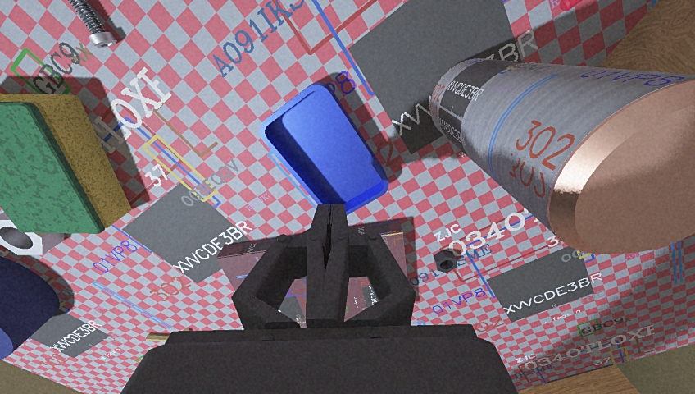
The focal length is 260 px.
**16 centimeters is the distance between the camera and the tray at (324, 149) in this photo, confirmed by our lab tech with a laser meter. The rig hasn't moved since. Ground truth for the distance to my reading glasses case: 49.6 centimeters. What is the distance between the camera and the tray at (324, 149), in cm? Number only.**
16

